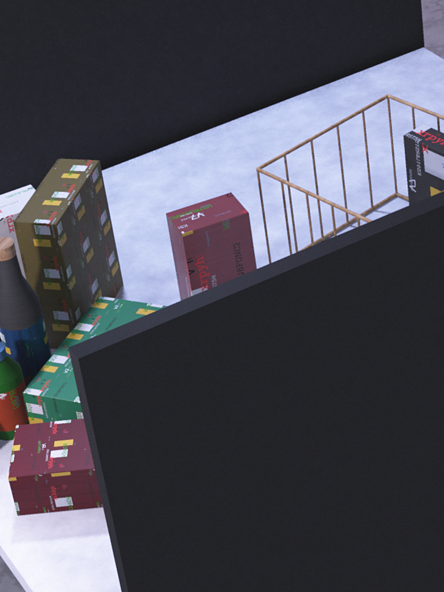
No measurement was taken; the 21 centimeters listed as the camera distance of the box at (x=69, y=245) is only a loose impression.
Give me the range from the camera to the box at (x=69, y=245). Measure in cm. 245 centimeters
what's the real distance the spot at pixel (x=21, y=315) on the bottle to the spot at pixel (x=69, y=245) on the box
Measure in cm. 14 centimeters
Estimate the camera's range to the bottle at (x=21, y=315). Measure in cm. 237 centimeters
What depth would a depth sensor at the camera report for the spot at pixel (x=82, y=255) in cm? 249 centimeters
